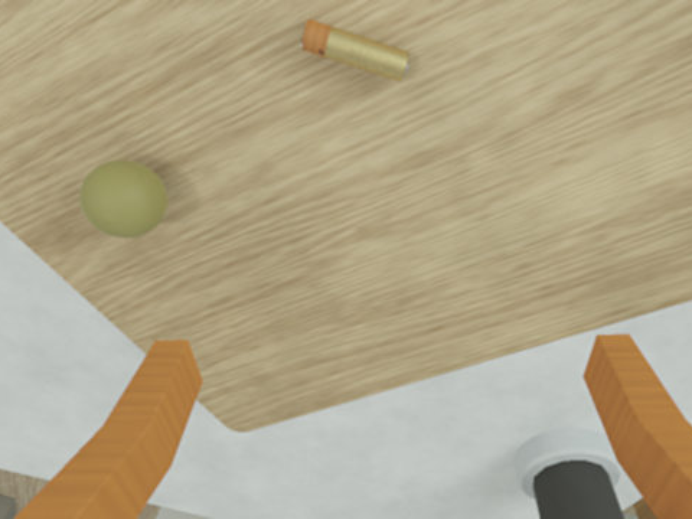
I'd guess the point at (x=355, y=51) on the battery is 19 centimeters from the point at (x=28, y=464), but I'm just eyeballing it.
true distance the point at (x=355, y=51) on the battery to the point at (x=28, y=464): 51 centimeters
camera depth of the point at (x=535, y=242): 30 centimeters
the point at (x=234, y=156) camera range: 29 centimeters
